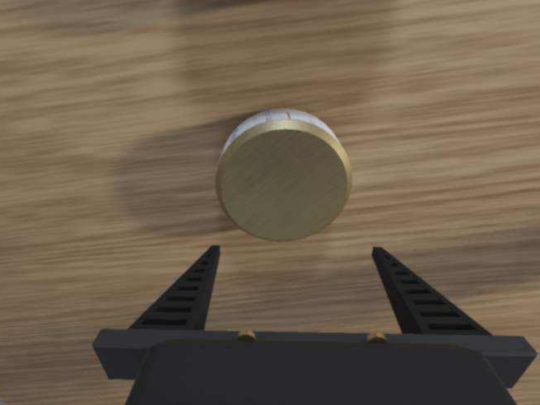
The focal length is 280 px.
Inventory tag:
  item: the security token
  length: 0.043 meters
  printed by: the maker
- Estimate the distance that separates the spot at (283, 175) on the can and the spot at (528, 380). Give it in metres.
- About 0.435 meters apart.
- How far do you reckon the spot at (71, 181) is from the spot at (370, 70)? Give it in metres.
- Straight line: 0.219 meters.
